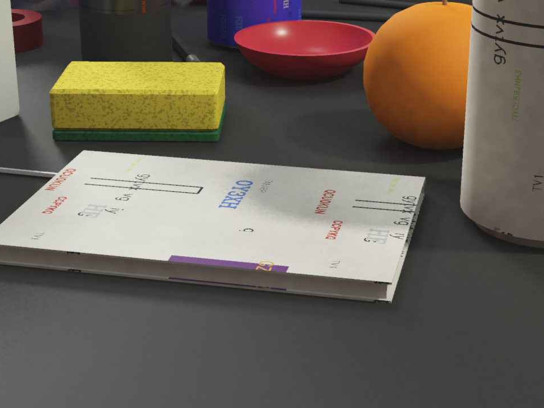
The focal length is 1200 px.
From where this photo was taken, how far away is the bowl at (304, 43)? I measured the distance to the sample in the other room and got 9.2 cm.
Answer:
about 80.8 cm
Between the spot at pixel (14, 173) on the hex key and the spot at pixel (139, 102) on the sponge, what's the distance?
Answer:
about 8 cm
